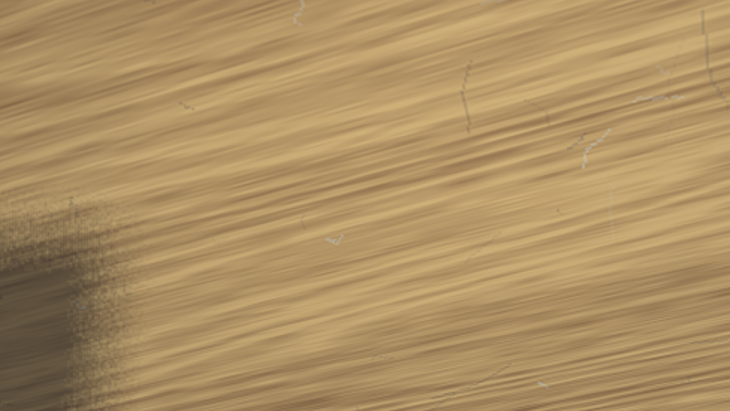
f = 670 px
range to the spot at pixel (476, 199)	10.5cm
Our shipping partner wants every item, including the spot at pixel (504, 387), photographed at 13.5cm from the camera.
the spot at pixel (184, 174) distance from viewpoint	10.3cm
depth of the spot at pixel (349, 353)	12.4cm
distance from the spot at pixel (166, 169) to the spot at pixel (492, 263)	5.5cm
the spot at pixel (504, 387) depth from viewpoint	12.9cm
